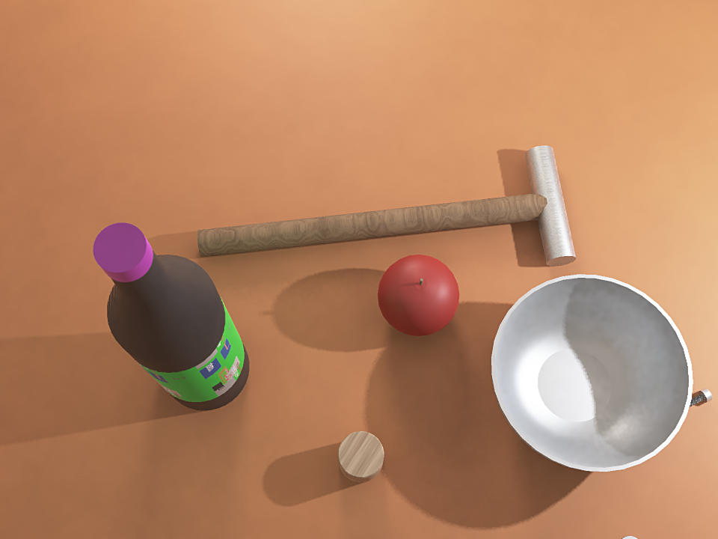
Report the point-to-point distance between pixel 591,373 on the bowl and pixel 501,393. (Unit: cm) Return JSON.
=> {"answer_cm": 9.5}
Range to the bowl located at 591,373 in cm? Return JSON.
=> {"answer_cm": 77.6}
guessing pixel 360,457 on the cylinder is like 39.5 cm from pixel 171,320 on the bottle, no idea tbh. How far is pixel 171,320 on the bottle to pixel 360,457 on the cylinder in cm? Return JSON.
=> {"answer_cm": 22.9}
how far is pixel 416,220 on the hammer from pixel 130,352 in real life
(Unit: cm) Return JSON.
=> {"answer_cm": 30.9}
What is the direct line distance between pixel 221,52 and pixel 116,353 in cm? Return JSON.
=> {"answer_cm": 31.9}
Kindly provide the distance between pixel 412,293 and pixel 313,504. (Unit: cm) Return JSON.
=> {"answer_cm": 19.5}
